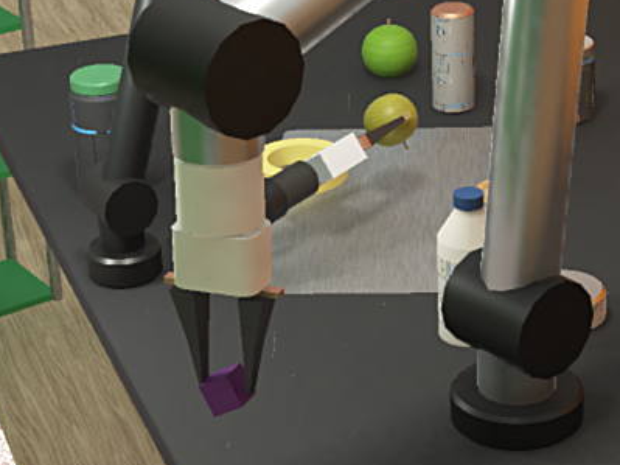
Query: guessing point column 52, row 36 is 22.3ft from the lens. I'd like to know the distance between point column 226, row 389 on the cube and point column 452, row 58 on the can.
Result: 3.3ft
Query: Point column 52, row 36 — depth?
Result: 17ft
